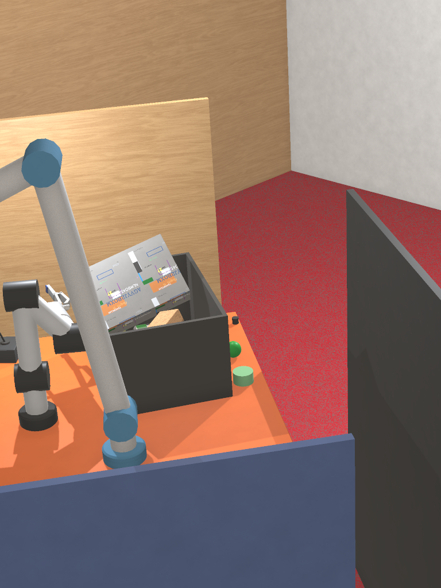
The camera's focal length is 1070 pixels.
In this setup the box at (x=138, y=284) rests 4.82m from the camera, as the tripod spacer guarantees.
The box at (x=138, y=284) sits 4.82m from the camera.
